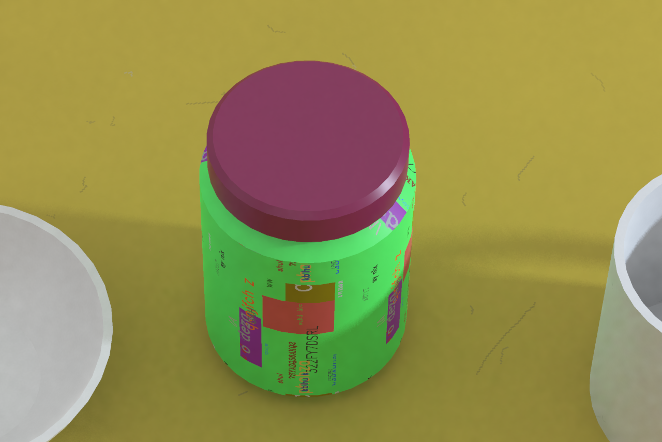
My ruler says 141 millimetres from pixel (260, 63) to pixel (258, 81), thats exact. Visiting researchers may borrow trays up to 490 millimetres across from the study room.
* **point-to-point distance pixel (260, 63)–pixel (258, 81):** 141 millimetres
